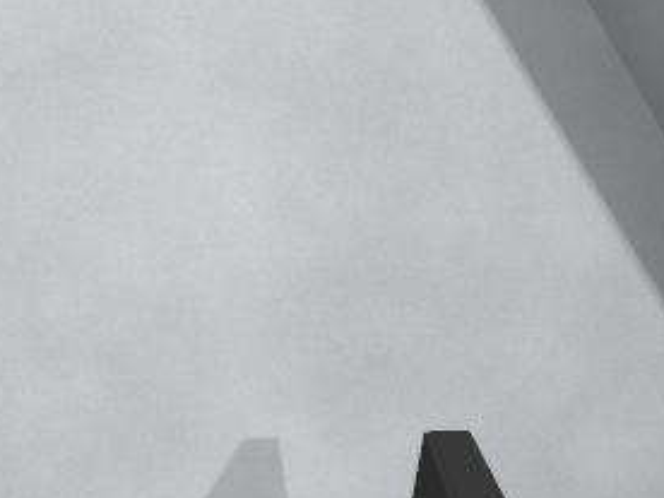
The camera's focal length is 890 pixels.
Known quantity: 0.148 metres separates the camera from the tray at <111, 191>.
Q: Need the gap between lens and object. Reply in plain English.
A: The depth is 0.148 metres.
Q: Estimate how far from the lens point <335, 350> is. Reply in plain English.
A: 0.164 metres.
